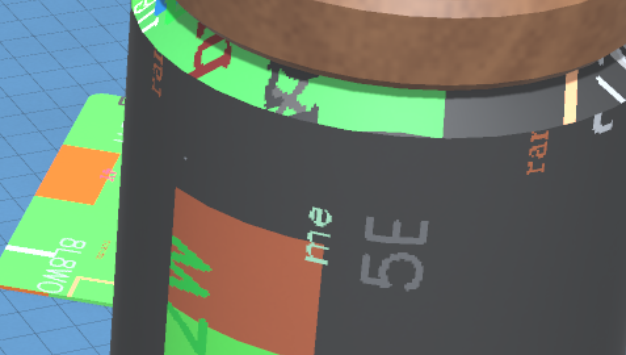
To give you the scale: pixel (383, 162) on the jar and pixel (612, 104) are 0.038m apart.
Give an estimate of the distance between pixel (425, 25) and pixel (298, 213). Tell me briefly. The 3D distance between pixel (425, 25) and pixel (298, 213) comes to 0.037m.
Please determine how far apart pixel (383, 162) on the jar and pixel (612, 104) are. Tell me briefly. The distance from pixel (383, 162) on the jar to pixel (612, 104) is 0.038m.
